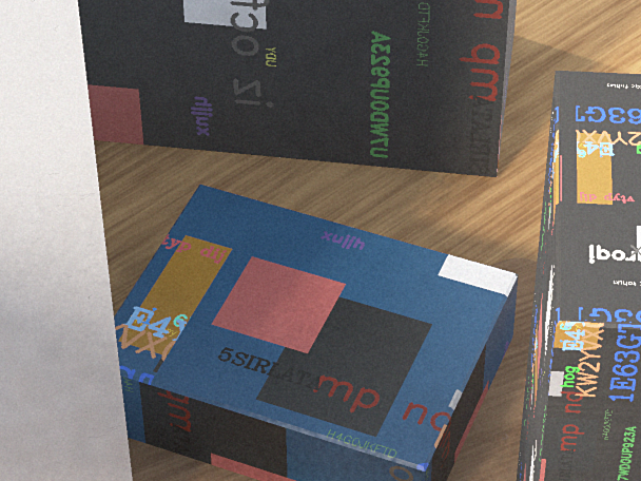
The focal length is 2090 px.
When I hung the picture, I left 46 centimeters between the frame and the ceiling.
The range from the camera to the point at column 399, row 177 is 61 centimeters.
